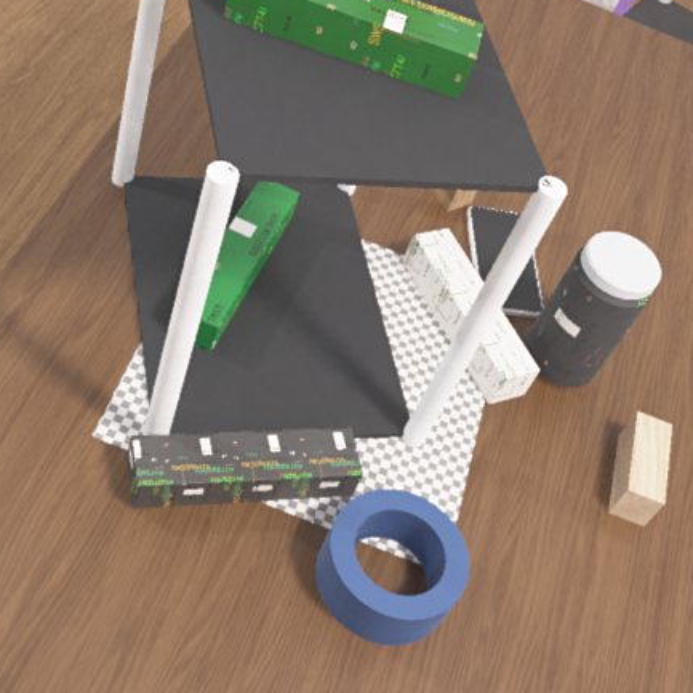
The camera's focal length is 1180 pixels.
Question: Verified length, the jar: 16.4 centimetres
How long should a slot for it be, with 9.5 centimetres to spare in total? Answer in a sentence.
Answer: That comes to 25.9 centimetres.

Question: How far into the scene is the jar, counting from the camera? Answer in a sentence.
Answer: The depth is 110.5 centimetres.

